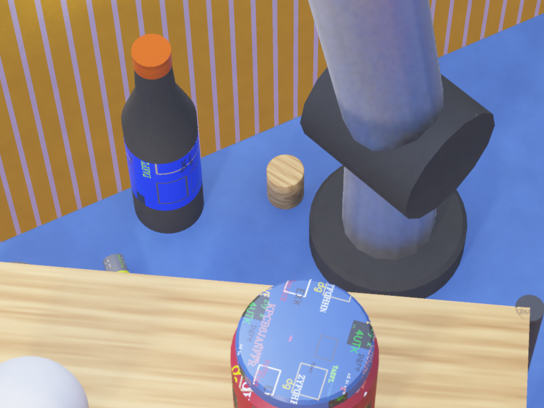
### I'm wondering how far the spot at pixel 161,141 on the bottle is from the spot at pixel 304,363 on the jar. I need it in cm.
44.9

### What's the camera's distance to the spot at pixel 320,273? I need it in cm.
153.7

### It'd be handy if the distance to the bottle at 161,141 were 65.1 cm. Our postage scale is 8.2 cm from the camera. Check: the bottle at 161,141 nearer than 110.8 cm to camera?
No.

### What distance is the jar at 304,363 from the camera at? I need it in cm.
101.8

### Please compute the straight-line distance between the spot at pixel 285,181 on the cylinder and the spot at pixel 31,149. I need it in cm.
65.8

